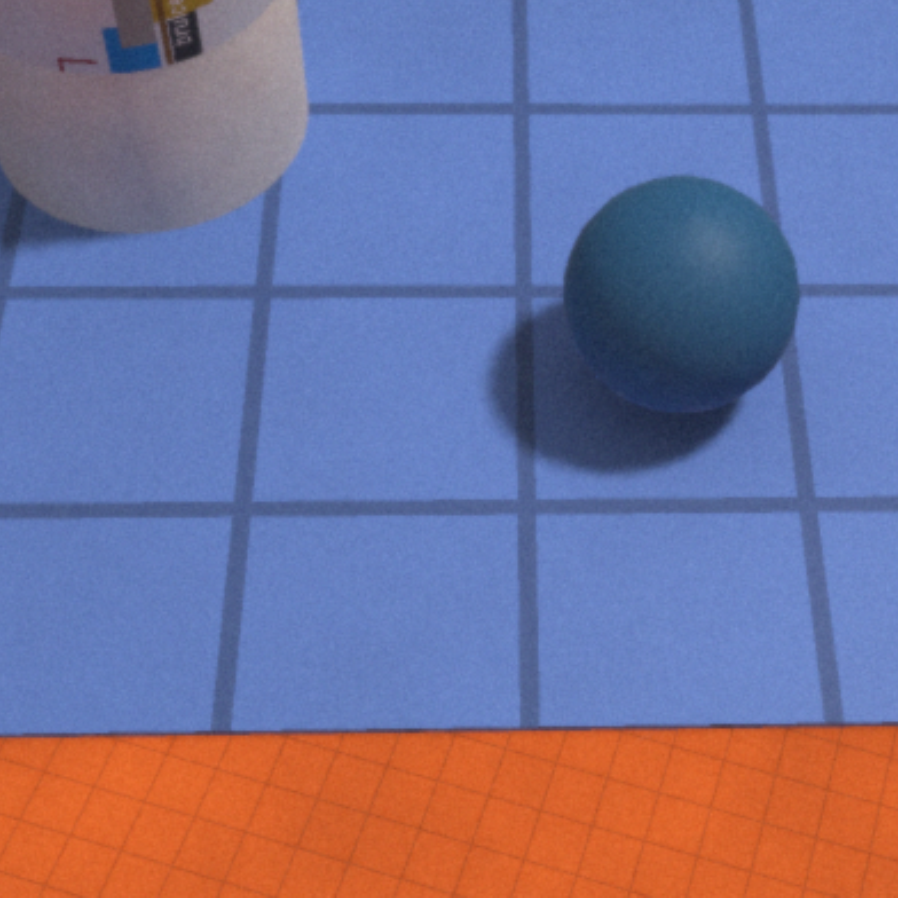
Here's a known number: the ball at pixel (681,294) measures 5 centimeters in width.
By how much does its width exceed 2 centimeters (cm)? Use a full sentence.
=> That comes to 3 centimeters.
